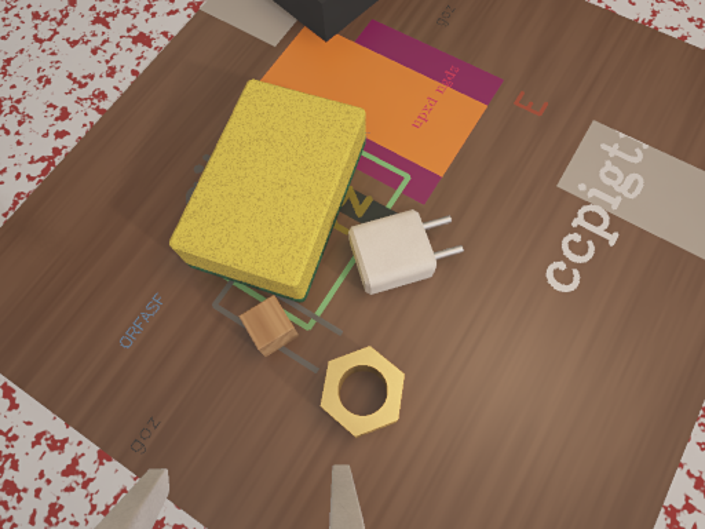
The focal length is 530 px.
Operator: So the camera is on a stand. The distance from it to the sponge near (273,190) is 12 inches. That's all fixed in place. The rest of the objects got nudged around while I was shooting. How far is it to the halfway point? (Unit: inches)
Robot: It works out to 6 inches.
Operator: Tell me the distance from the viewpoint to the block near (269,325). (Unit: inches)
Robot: 11.5 inches from the camera.
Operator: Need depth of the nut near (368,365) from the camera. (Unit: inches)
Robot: The camera is 11.2 inches from the nut near (368,365).
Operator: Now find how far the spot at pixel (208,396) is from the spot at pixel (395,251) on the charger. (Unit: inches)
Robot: 5.3 inches
